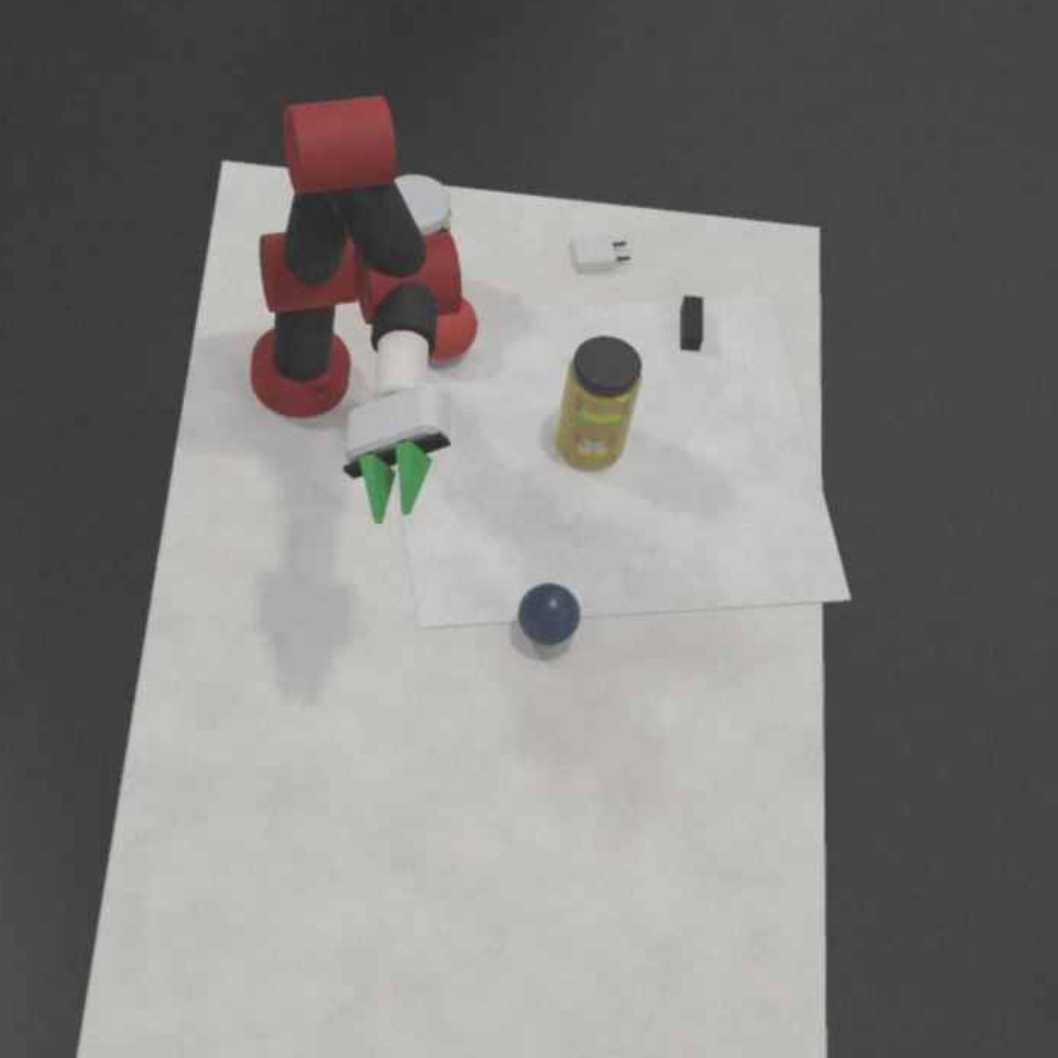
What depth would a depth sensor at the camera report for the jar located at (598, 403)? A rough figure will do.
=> About 2.4 meters.
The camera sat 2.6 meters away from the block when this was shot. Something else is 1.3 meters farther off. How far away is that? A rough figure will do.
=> 3.9 meters.
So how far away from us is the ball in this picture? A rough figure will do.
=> About 2.4 meters.
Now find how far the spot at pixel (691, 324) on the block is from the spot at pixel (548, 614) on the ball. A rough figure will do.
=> About 0.4 meters.
